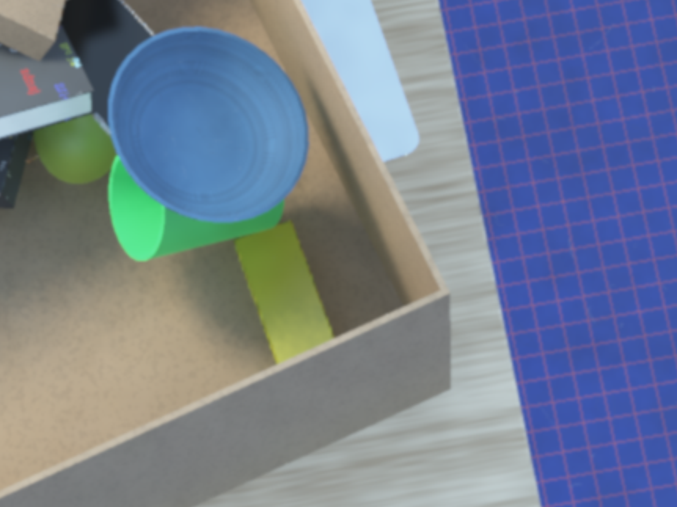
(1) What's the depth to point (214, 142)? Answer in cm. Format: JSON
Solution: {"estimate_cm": 199}
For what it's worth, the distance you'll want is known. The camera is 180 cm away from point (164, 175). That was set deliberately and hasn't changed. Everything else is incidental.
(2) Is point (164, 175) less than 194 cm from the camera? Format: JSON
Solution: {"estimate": true}
